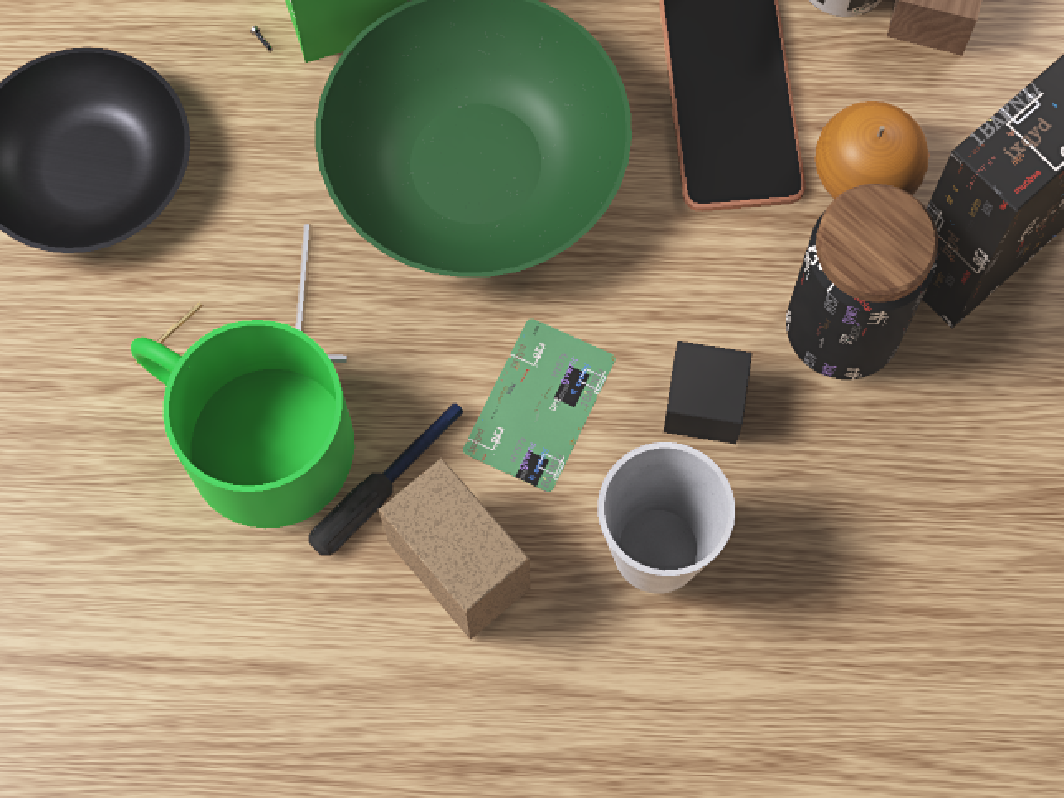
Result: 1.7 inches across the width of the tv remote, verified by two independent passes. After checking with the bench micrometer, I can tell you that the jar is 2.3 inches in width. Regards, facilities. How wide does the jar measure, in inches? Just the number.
2.3

